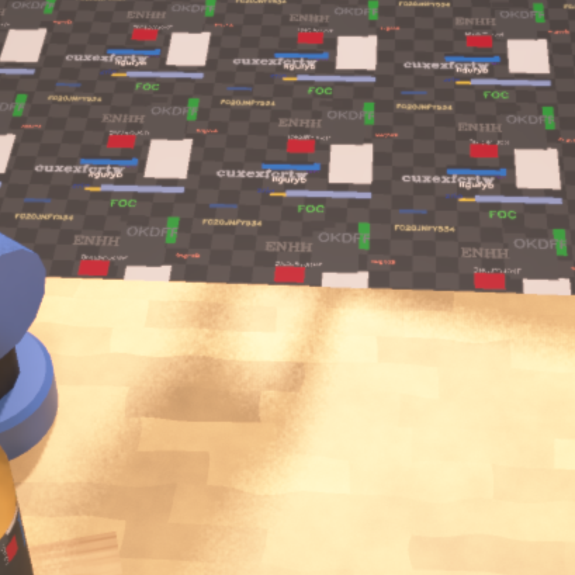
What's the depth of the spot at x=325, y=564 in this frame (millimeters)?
878 mm.

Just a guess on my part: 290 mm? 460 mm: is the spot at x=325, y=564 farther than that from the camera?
Yes.

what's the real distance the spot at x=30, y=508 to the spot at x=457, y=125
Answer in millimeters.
1367 mm.

